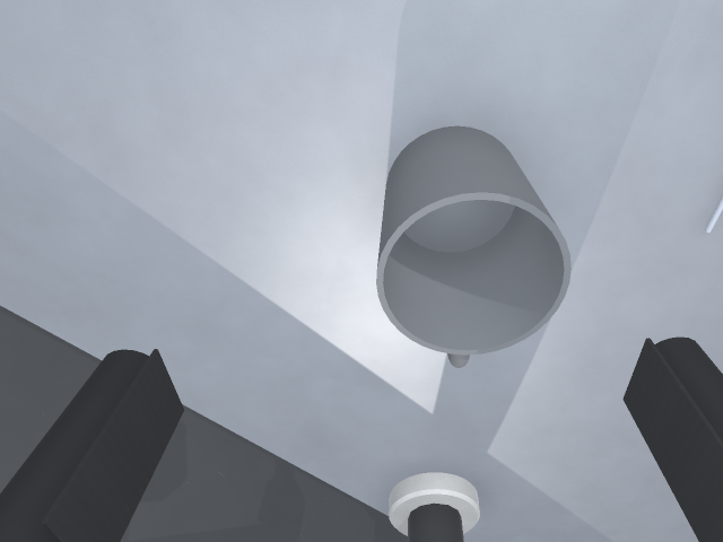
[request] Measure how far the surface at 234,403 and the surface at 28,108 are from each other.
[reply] around 248 mm
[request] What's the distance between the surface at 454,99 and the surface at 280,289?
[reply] around 172 mm
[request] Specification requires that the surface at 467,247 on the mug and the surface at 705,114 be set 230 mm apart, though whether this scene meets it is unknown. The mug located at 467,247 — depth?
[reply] around 285 mm
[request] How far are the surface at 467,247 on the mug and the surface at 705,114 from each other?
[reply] around 153 mm
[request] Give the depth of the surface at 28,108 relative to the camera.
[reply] around 268 mm
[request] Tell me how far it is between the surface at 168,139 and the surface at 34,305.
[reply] around 177 mm
